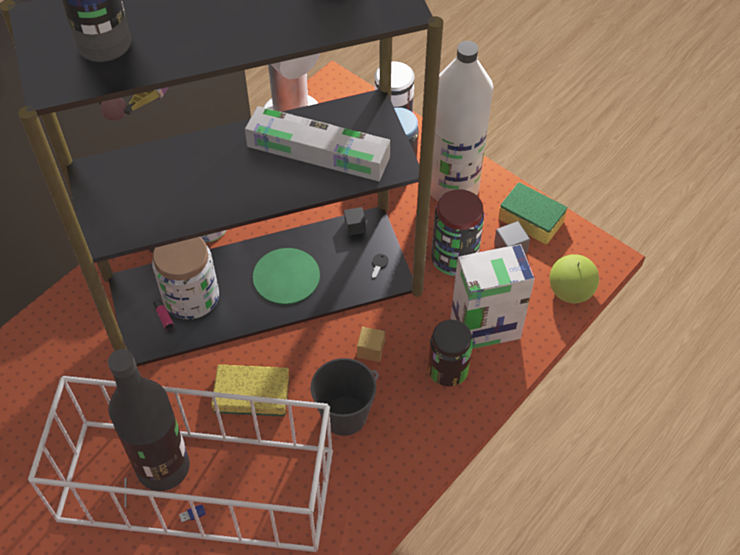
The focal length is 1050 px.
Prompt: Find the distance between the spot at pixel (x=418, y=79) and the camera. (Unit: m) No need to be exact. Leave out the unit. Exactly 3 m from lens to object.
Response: 3

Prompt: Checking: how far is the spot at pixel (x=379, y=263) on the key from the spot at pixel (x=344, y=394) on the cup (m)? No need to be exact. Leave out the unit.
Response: 0.2

